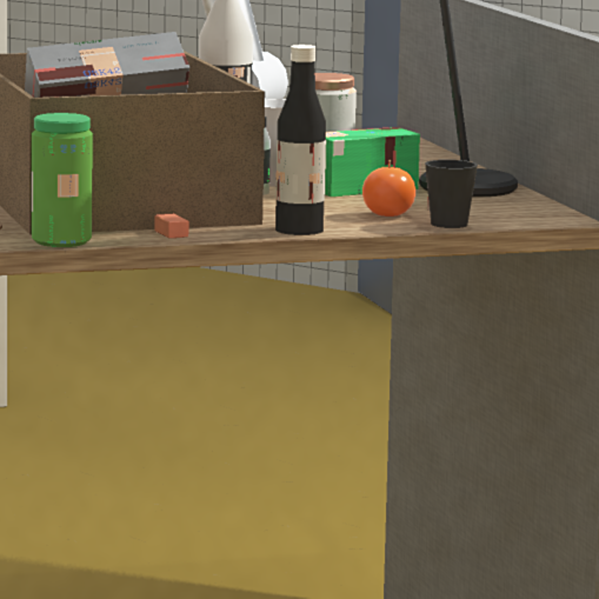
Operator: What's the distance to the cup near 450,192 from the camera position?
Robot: 3.2 meters.
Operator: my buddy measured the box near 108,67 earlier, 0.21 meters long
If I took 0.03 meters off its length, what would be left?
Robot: 0.18 meters.
